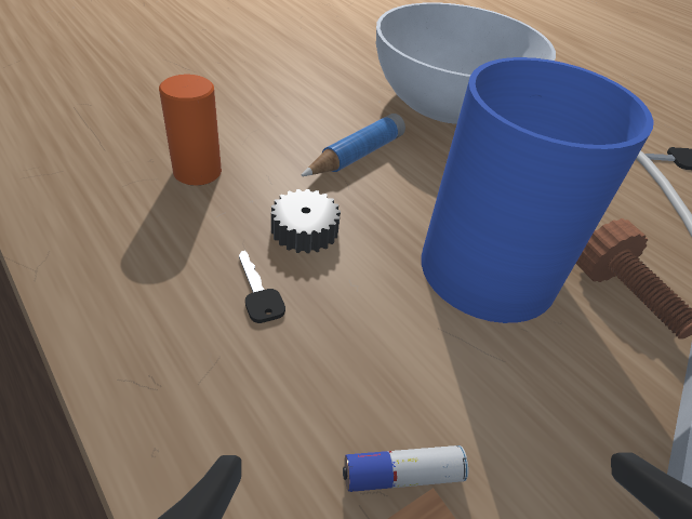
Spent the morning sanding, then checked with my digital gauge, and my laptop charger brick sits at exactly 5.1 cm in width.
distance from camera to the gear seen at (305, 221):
31 cm
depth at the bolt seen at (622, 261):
29.8 cm
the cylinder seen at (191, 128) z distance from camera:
31.7 cm
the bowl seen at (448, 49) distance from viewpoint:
48.3 cm
